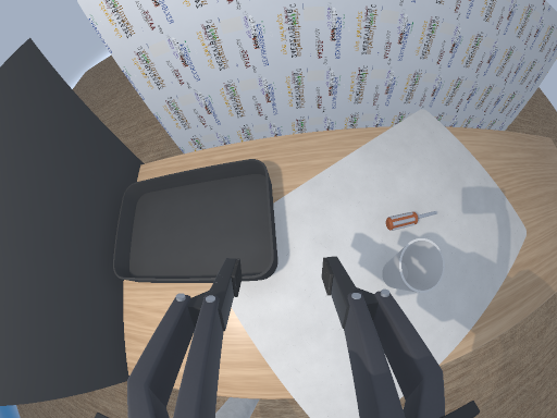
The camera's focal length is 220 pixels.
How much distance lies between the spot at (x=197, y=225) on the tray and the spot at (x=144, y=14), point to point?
about 48.6 cm
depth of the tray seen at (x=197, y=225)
about 39.8 cm
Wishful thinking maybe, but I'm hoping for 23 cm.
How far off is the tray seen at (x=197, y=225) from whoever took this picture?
about 39.8 cm
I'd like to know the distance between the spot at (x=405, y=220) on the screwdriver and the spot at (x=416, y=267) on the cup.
about 8.1 cm
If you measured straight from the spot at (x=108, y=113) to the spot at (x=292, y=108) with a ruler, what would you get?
about 251.8 cm
